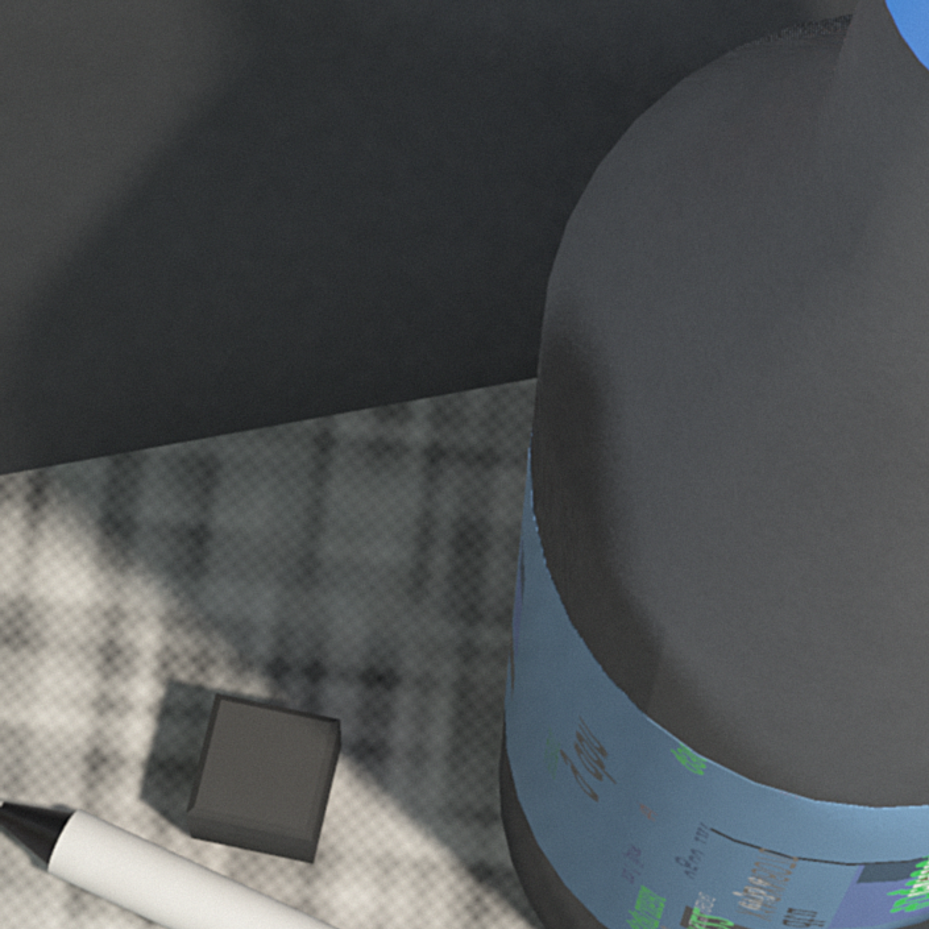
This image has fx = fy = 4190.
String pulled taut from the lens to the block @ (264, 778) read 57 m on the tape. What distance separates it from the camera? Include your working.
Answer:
57 m can't be right, so I'll go by the picture.
Physical size: about 1.8 cm
Edge pixels: (198, 764), (330, 792)
Size in the image = sqrt((330 - 198)^2 + (792 - 764)^2) = 135 px
Depth = focal length * physical size / size in the image = 4190 * 1.8 / 135 = 55.9 cm
